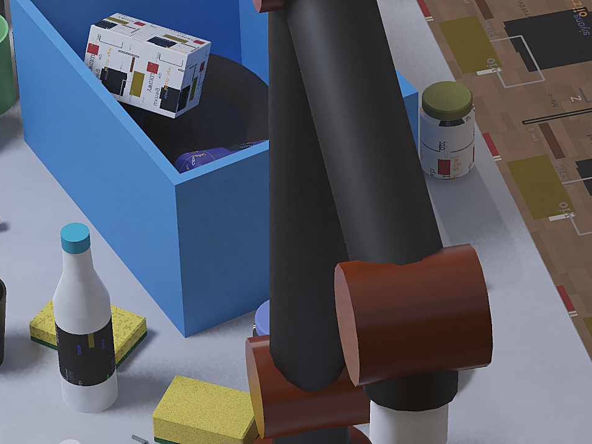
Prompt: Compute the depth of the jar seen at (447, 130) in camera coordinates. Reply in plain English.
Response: It's roughly 3.65 meters from the lens.

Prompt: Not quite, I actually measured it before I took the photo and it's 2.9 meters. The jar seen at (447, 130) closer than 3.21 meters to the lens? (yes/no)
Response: Yes.

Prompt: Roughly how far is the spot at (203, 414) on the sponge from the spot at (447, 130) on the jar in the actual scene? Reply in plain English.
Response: Straight line: 0.4 meters.

